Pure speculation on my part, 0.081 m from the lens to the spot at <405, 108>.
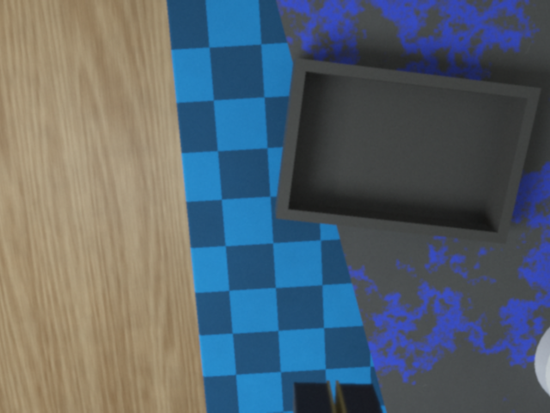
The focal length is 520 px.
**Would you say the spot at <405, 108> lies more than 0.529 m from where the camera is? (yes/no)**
no

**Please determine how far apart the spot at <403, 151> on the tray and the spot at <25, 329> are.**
approx. 1.006 m

